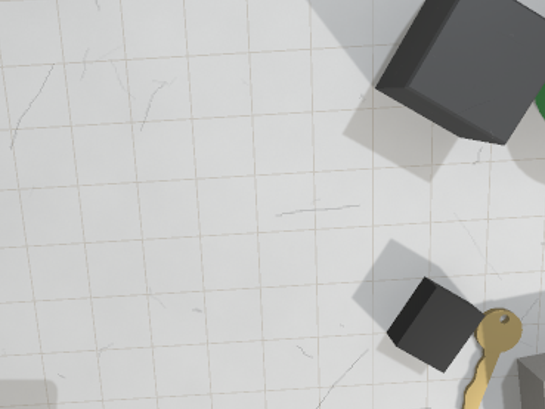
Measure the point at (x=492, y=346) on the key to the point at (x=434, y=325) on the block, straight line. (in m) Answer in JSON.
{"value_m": 0.035}
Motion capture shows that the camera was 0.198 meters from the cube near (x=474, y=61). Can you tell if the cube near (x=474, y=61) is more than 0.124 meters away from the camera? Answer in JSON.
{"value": true}
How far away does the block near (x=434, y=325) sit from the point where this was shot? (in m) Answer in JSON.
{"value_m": 0.241}
